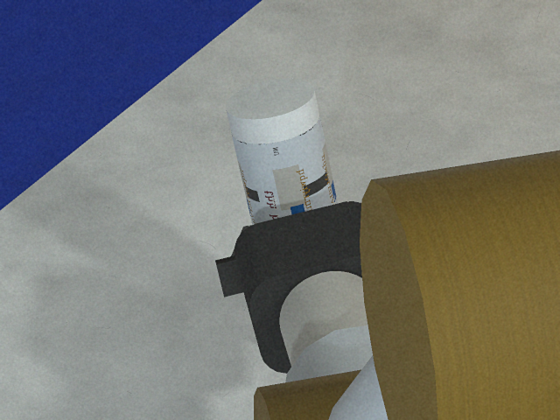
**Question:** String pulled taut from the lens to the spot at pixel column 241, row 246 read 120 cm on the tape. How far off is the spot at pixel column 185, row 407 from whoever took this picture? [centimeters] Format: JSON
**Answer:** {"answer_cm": 130.8}

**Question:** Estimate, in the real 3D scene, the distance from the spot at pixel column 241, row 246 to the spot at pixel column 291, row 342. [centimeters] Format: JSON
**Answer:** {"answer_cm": 10.5}

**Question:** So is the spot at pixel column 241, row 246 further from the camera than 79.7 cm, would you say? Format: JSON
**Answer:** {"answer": true}

